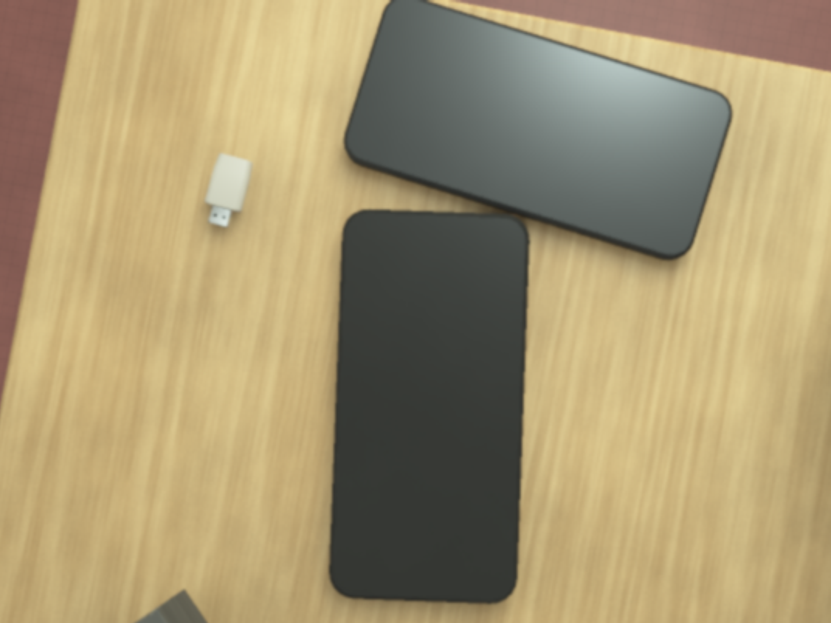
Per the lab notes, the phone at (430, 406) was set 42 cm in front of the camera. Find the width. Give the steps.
Depth = 42.0 cm, as given
Edges: (335, 402), (522, 409)
Size in pixels = √((522 − 335)² + (409 − 402)²) = 187 px
Focal length ≈ 1170 px
True size = depth × size in pixels ÷ focal length = 42.0 × 187 ÷ 1170 = 6.7 cm
